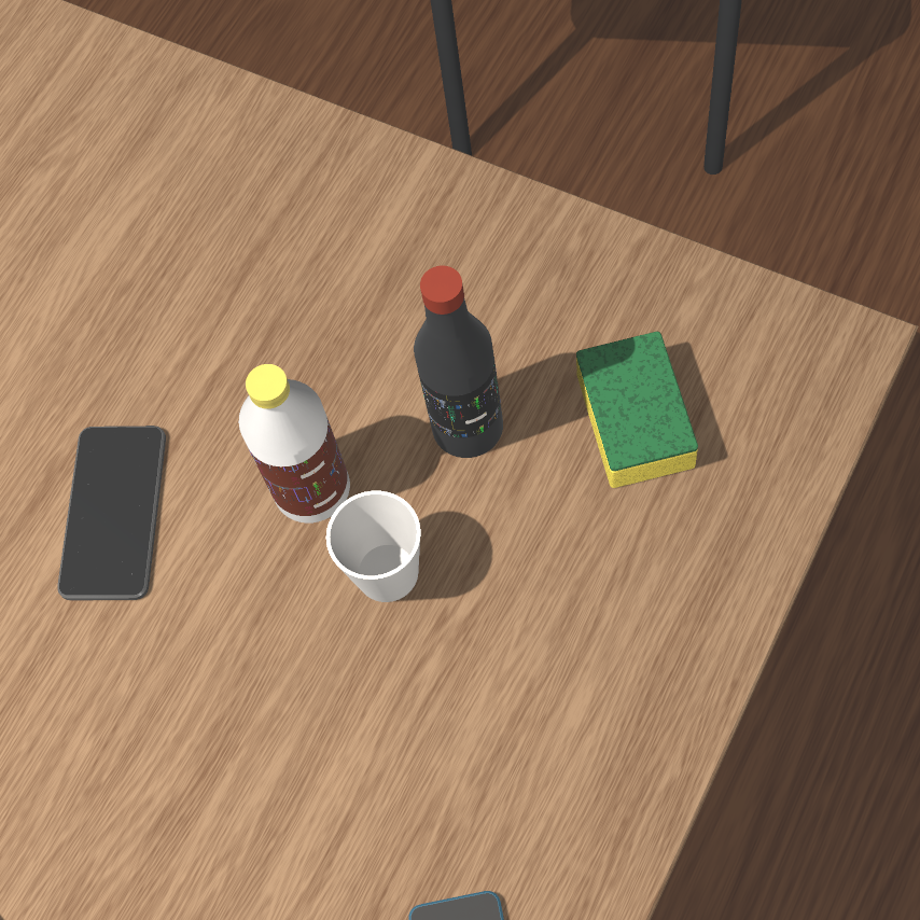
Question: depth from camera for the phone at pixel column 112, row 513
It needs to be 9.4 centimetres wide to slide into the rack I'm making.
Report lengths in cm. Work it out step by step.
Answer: Actual span ≈ 7.5 cm
Endpoints: (69, 508), (156, 518)
Apparent span = sqrt((156 - 69)^2 + (518 - 508)^2) = 88 px
Focal length ≈ 1560 px
Depth = focal length * actual span / apparent span = 1560 * 7.5 / 88 = 133.0 cm
